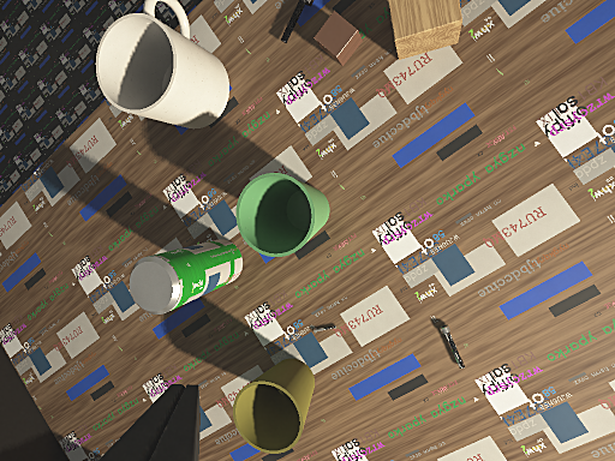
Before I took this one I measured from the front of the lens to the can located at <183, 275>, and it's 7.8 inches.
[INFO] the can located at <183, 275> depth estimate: 7.8 inches
